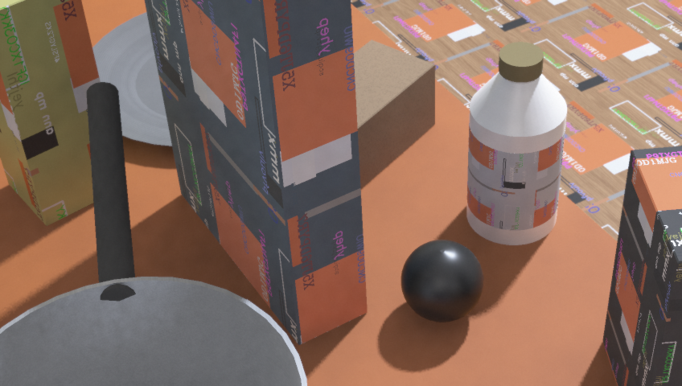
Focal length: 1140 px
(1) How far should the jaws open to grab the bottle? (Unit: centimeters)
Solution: 6.6
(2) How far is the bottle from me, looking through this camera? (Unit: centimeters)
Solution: 79
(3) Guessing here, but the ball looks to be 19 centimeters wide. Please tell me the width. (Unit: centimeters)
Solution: 5.5
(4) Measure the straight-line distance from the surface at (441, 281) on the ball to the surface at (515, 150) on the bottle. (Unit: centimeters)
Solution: 10.8
